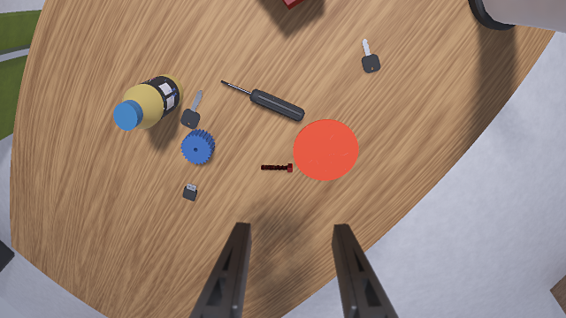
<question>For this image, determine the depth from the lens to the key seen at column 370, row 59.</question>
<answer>33.6 centimetres, roughly.</answer>
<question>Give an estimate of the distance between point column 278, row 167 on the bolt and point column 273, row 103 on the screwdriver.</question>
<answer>I get 9.1 centimetres.</answer>
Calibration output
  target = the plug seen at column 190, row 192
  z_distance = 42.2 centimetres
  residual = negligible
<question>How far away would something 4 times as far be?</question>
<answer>That comes to 168.8 centimetres.</answer>
